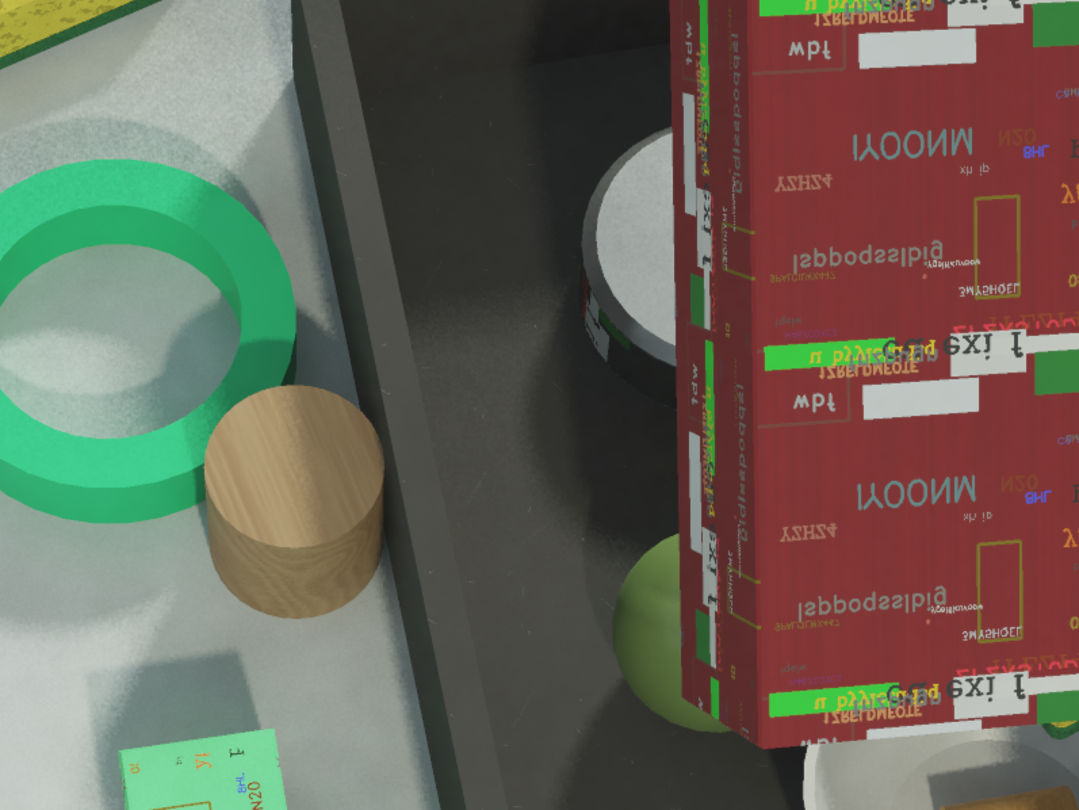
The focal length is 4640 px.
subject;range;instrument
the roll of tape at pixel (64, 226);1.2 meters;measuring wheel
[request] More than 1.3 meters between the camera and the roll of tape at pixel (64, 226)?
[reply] No.
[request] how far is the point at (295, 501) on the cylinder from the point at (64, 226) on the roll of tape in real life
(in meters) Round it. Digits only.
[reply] 0.1
